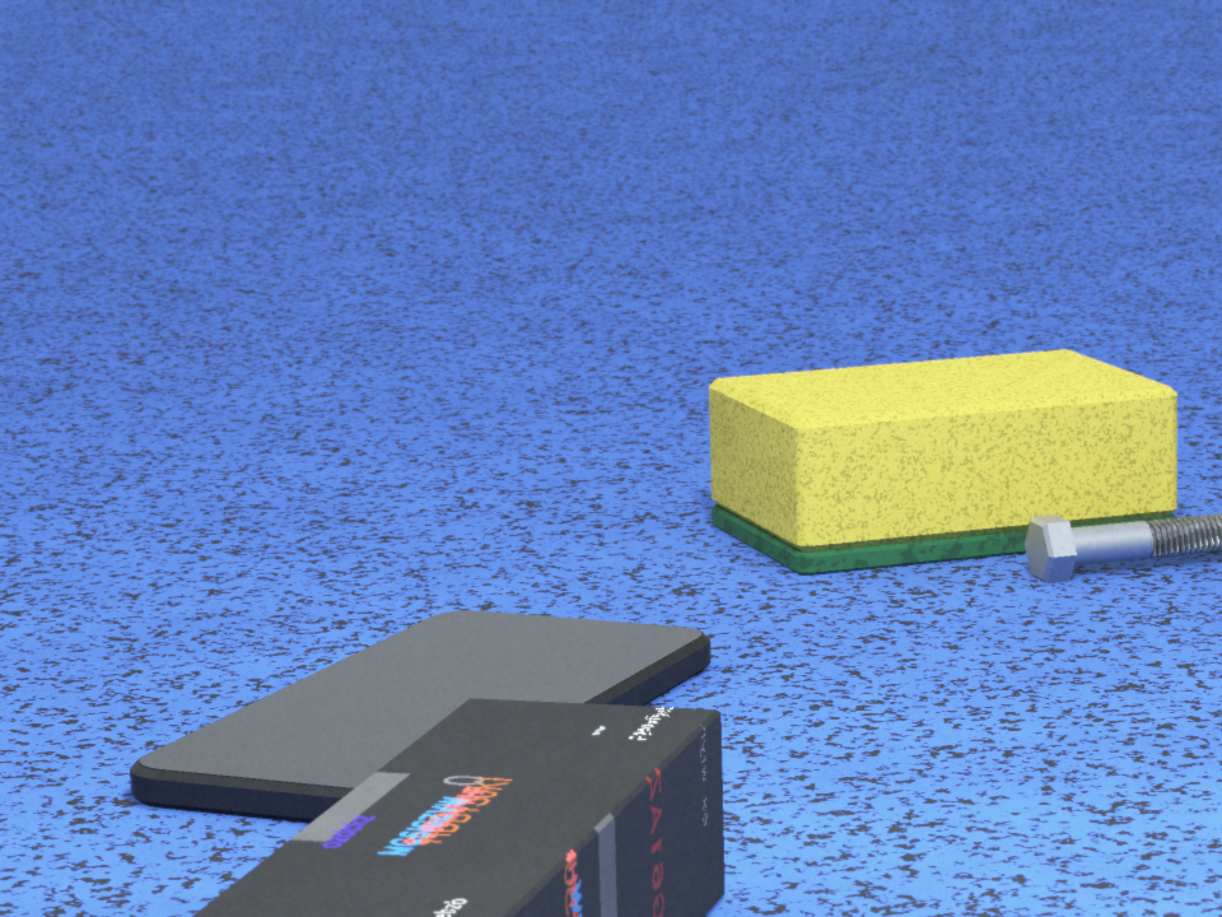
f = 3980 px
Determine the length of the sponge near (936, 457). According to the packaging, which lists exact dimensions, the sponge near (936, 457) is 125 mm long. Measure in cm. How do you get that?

Physical size = 12.5 cm (your figure)
Answer: 12.5 cm
